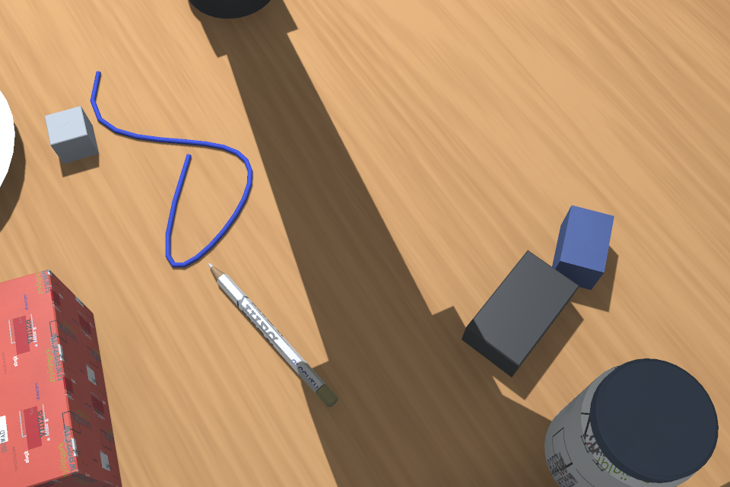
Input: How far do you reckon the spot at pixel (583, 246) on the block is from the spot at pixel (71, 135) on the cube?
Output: 365 mm
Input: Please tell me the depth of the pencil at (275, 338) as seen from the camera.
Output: 488 mm
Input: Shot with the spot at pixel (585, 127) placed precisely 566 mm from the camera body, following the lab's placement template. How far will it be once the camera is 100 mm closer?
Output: 466 mm
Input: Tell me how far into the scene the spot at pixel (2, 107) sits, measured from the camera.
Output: 549 mm
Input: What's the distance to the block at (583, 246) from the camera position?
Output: 490 mm
